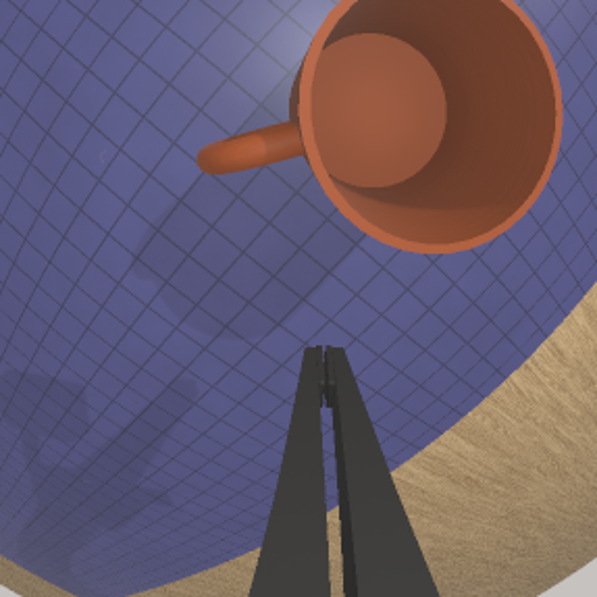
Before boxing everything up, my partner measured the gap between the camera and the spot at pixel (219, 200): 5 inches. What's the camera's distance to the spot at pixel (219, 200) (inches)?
5 inches.

